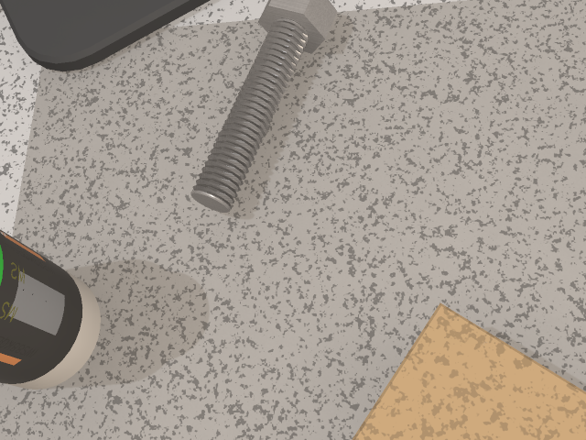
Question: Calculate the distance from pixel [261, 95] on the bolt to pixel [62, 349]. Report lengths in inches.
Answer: 4.4

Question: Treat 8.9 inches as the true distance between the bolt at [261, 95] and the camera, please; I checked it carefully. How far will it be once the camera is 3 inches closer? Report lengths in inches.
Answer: 5.9

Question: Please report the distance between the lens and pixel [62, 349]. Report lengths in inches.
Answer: 8

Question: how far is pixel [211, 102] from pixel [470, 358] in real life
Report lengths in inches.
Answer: 5.3

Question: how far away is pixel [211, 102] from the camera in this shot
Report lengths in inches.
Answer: 9.8

